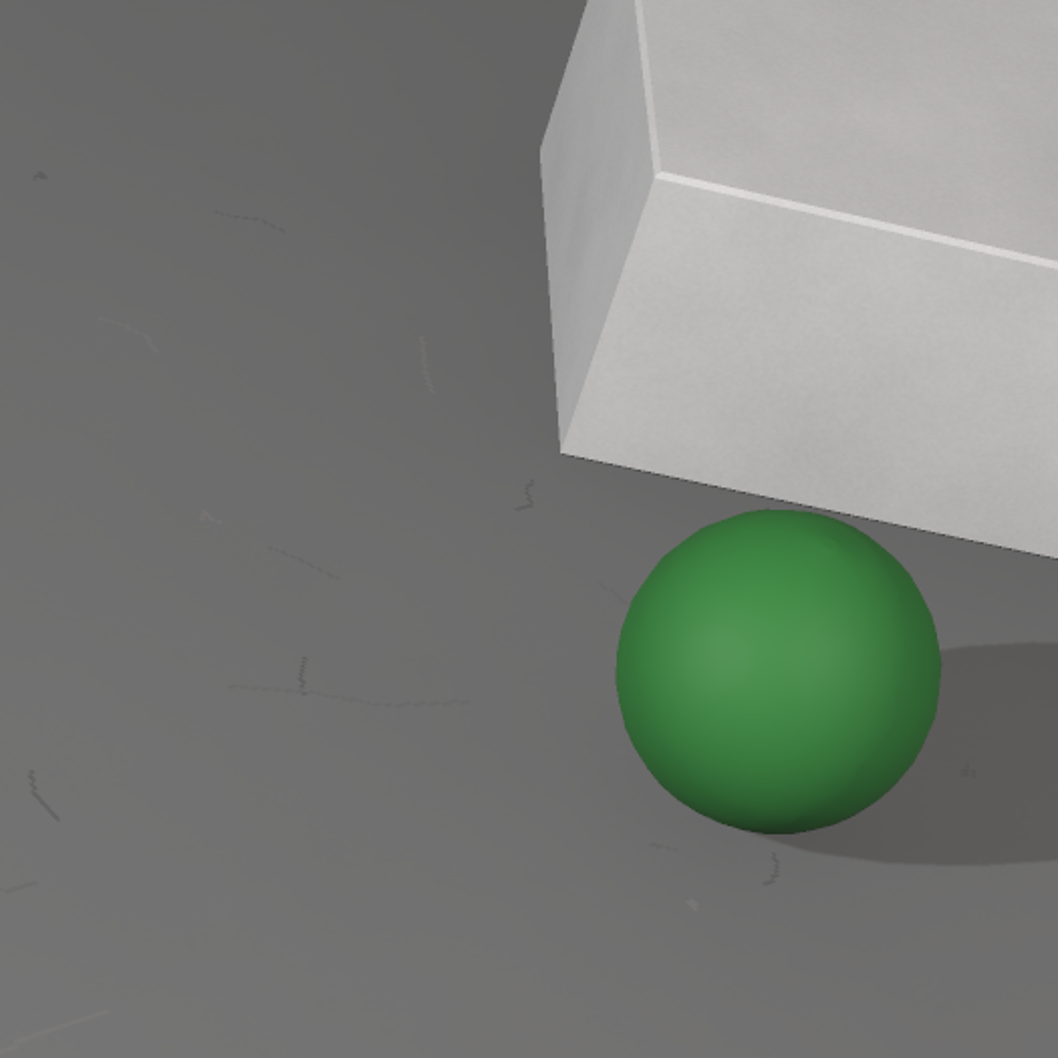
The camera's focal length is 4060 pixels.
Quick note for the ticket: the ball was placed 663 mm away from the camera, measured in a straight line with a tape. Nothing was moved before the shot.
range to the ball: 663 mm
